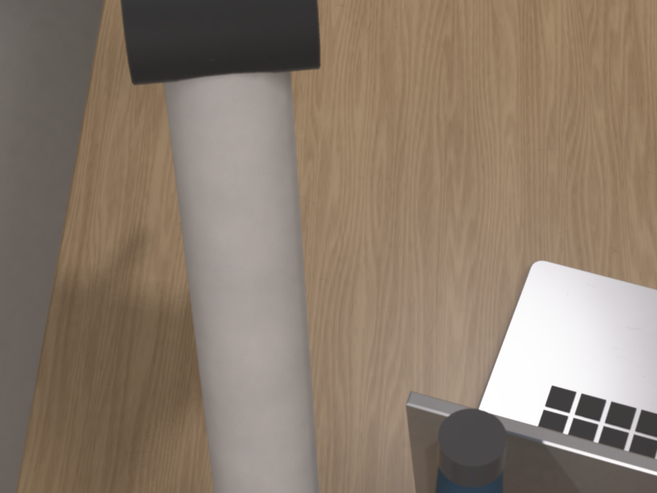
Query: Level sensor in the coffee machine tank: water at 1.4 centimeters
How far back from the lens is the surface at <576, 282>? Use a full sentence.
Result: Seen from the camera, the surface at <576, 282> lies at a depth of 125.6 centimeters.
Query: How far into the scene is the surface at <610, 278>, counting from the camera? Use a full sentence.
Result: The surface at <610, 278> has a depth from the camera of 125.7 centimeters.
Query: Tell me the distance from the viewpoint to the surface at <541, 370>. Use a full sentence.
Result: Seen from the camera, the surface at <541, 370> lies at a depth of 121.4 centimeters.
